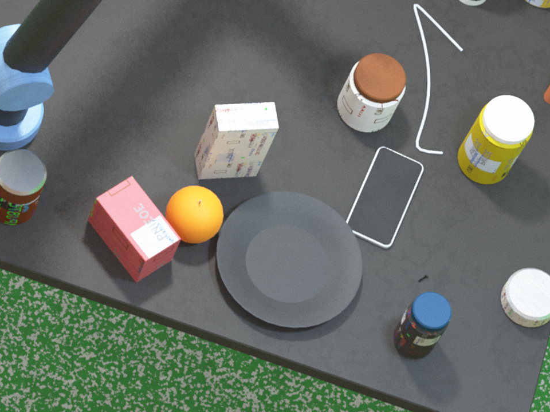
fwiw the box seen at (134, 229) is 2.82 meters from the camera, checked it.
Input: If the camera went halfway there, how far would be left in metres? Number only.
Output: 1.41
